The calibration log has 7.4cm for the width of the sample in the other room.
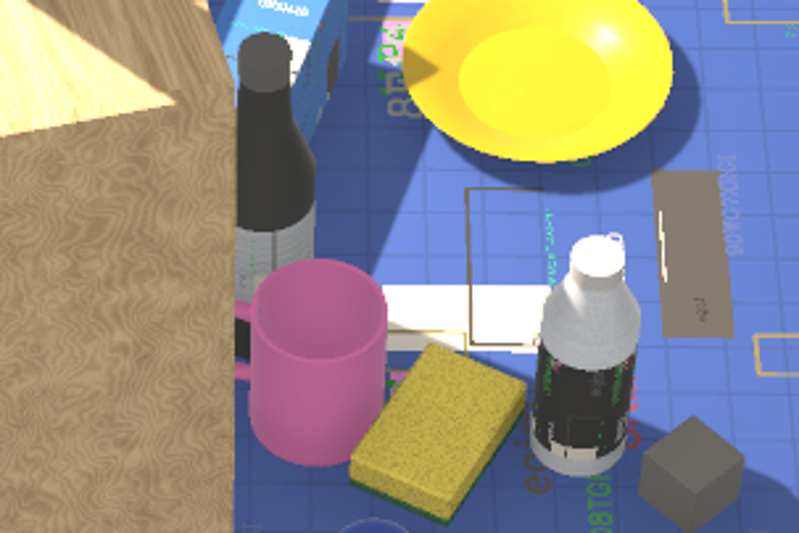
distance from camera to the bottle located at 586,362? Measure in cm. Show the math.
Actual span ≈ 5.5 cm
Opposite edges: (537, 350), (634, 361)
Span in the image = √((634 − 537)² + (361 − 350)²) = 98 px
Focal length ≈ 3990 px
Distance from the camera = focal length × actual span ÷ span in the image = 3990 × 5.5 ÷ 98 = 223.9 cm
